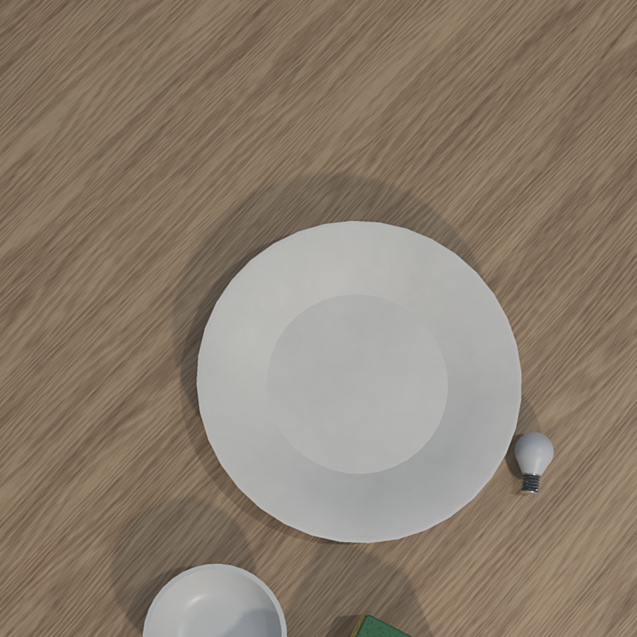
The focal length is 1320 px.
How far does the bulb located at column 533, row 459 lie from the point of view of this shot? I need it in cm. 81.6
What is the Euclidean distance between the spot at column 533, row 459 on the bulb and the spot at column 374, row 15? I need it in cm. 31.9
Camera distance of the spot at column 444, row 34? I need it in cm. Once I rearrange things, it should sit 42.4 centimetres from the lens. 89.7
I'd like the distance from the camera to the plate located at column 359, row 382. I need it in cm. 83.8
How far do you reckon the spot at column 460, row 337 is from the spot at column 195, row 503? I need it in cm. 19.8
